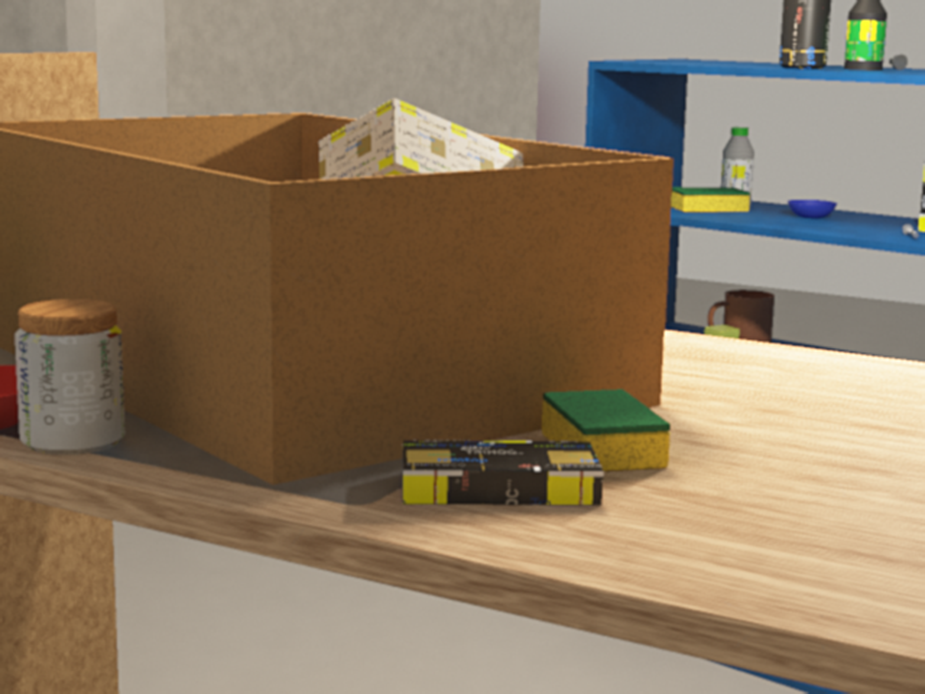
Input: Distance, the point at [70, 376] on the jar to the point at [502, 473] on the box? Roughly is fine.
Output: Approximately 34 cm
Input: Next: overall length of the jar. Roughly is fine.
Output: Approximately 12 cm
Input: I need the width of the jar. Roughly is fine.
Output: Approximately 8 cm
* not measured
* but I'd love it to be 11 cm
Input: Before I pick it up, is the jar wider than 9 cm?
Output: Nope
